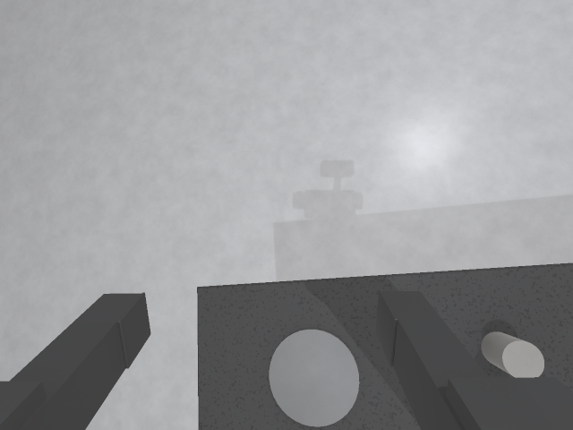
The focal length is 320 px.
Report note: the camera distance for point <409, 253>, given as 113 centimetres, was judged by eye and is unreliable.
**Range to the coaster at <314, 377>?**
30 centimetres

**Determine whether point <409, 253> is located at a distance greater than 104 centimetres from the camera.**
no

